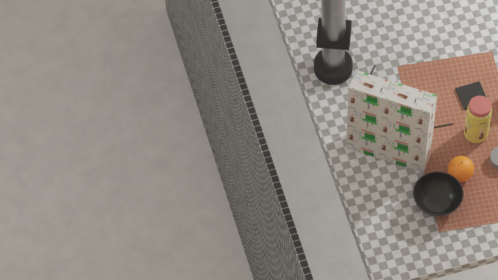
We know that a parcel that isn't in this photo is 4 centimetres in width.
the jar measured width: 6 centimetres
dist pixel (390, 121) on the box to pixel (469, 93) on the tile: 35 centimetres
